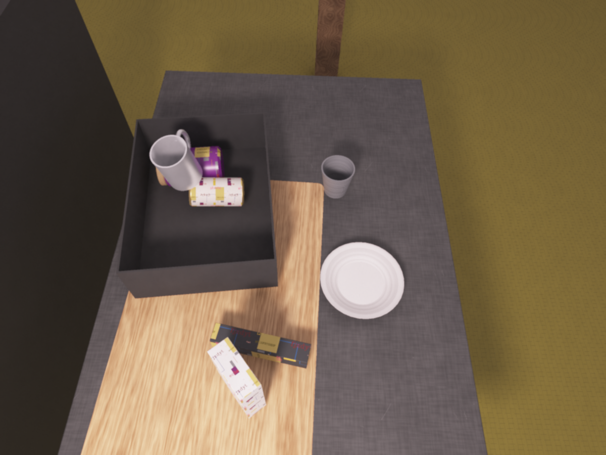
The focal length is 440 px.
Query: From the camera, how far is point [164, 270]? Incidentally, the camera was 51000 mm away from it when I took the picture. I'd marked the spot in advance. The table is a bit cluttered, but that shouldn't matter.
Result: 51000 mm can't be right. It looks like about 834 mm.
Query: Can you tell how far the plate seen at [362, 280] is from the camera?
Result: 956 mm
